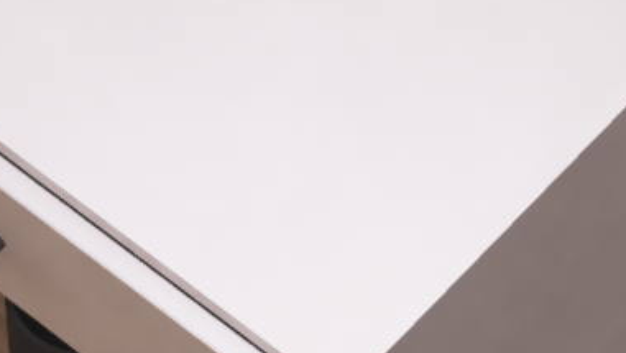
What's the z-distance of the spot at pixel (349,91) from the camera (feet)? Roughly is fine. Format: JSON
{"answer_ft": 5}
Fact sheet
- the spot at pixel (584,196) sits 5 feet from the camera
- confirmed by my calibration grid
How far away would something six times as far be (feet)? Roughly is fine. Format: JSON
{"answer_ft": 30}
